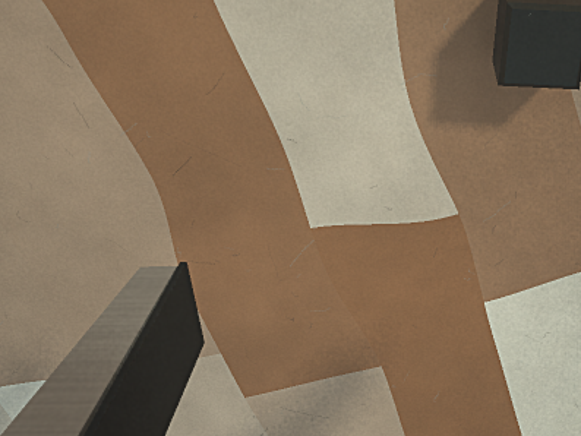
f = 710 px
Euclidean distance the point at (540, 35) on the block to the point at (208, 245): 13 centimetres.
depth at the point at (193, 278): 25 centimetres.
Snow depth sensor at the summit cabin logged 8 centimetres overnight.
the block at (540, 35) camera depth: 16 centimetres.
